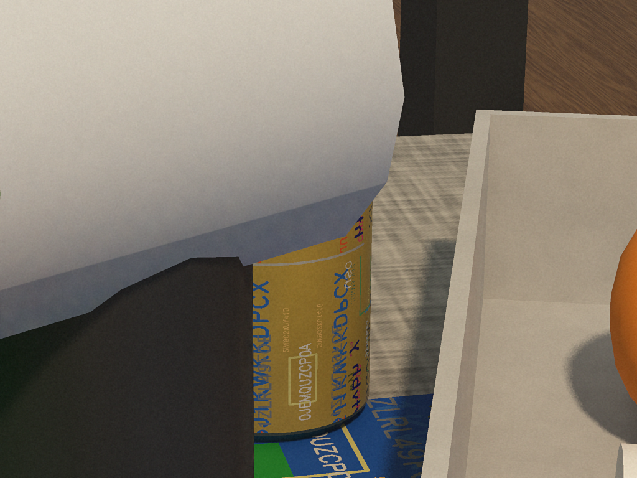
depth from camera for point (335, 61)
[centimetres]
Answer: 28.2 centimeters.
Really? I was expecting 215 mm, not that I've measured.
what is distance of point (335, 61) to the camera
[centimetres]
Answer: 28.2 centimeters.
